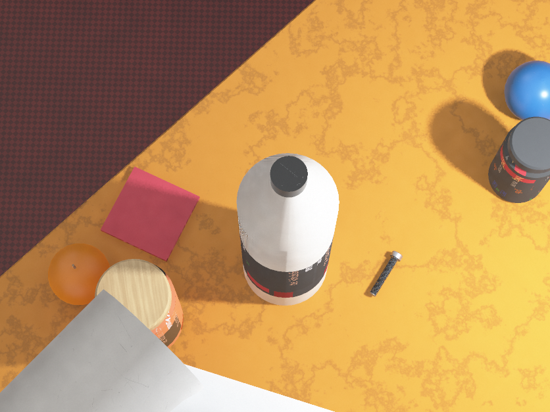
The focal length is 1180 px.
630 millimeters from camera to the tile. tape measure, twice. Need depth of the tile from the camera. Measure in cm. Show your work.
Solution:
Distance = 63.0 cm, as given
No estimate is needed, so the answer is 63.0 cm.
